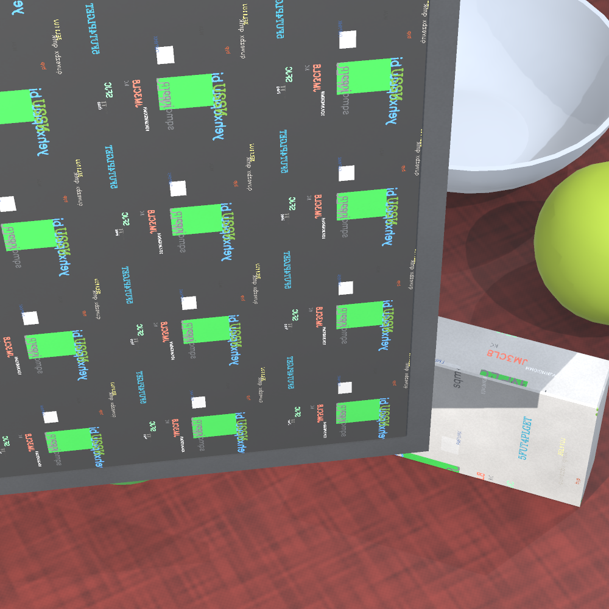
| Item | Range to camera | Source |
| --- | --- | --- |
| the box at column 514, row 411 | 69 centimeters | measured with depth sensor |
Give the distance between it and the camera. 69 centimeters.
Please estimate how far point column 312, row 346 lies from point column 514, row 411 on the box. 16.2 centimeters.
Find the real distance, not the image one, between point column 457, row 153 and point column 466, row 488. 21.4 centimeters.
